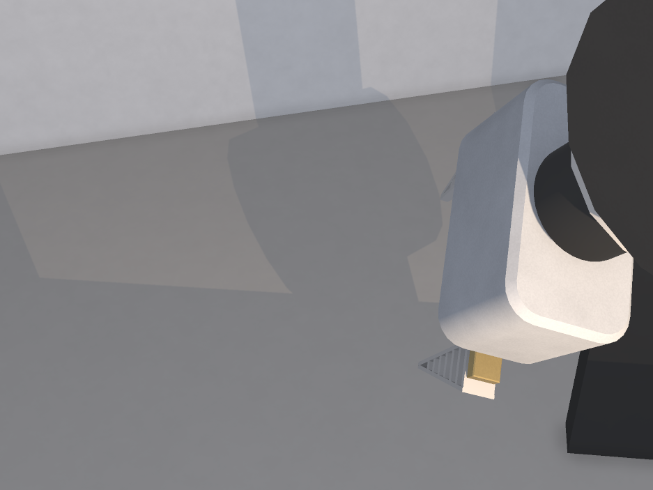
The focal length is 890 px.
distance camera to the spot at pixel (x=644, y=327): 160.3 centimeters.
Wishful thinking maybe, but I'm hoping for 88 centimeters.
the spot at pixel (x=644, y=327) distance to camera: 160.3 centimeters.
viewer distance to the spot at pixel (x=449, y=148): 273.9 centimeters.
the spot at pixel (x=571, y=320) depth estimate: 33.9 centimeters.
